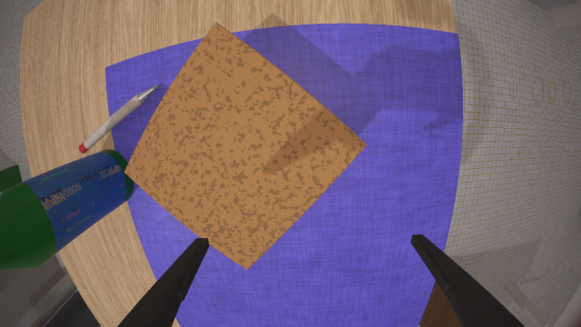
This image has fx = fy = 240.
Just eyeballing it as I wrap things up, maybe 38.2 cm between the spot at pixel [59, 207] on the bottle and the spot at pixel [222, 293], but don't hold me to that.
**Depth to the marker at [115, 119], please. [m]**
It's roughly 0.202 m from the lens.

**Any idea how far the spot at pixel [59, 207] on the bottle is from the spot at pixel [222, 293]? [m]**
0.216 m

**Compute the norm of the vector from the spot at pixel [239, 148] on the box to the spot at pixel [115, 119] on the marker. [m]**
I get 0.161 m.

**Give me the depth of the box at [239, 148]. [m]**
I'd say 0.152 m.

